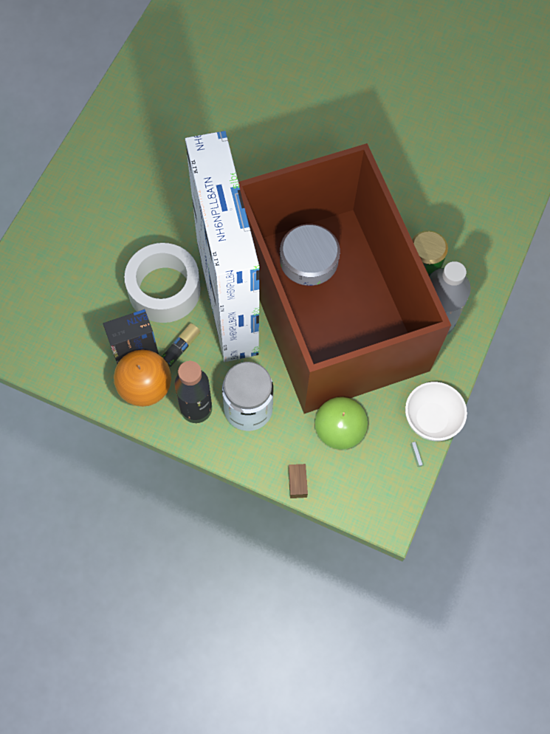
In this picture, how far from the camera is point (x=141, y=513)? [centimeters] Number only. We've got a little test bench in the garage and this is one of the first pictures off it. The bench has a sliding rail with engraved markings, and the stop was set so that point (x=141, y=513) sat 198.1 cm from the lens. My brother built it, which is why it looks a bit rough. 198.1
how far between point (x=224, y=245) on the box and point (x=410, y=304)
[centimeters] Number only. 30
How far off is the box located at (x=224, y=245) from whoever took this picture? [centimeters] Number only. 106.1
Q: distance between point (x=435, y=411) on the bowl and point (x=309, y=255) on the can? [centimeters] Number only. 26
